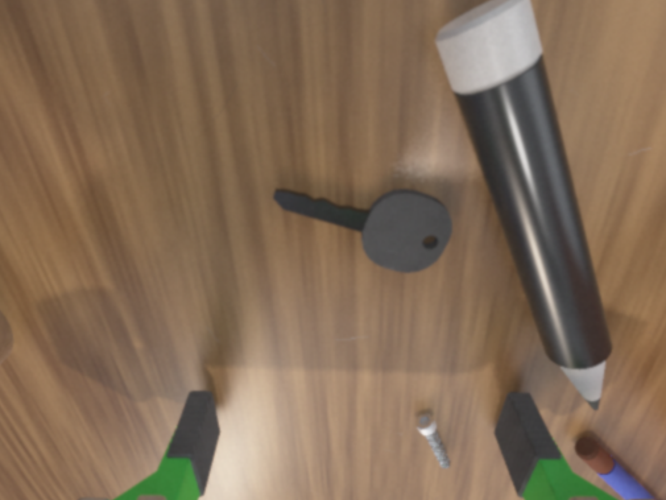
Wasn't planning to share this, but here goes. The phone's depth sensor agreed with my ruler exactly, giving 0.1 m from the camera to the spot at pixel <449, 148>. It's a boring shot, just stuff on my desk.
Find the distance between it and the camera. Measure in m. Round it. No need to estimate: it's 0.1 m.
